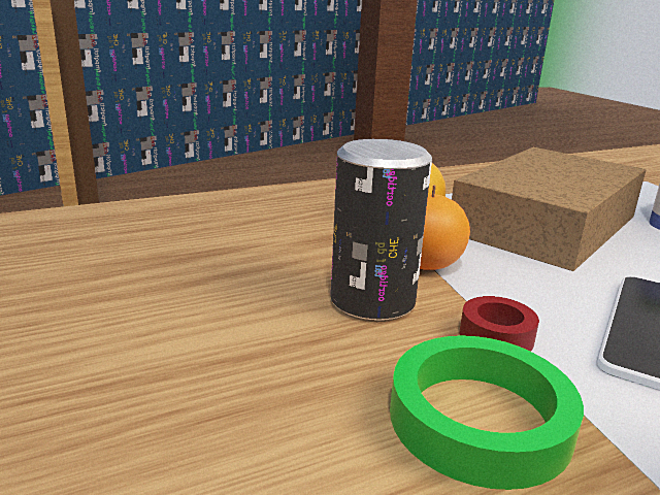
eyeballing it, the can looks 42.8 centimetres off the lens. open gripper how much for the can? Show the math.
Depth ~ 41.6 cm
Endpoints: (334, 226), (423, 234)
Size in pixels = sqrt((423 - 334)**2 + (234 - 226)**2) = 89 px
Focal length ~ 590 px
Actual size = depth * size in pixels / focal length = 41.6 * 89 / 590 = 6.3 cm
